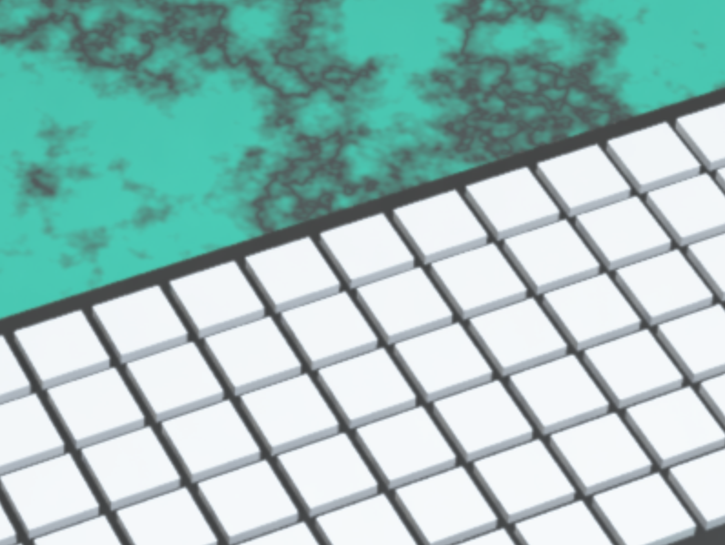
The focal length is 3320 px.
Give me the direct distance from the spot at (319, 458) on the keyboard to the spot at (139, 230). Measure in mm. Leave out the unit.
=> 96
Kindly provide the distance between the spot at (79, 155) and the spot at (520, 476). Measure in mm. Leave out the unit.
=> 152
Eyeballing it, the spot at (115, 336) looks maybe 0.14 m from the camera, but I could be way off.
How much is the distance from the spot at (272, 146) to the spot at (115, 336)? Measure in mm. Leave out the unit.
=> 89
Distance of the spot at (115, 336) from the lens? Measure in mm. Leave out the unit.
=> 740
